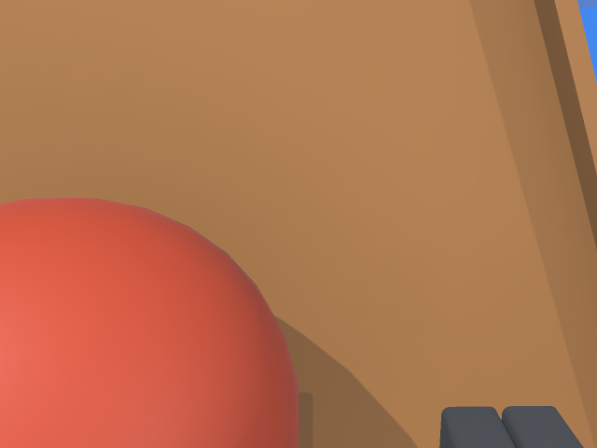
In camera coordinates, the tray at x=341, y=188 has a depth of 0.108 m.
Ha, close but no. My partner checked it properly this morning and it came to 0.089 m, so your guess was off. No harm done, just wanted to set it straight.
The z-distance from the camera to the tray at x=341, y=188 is 0.089 m.
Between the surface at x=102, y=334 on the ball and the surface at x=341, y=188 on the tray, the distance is 0.049 m.
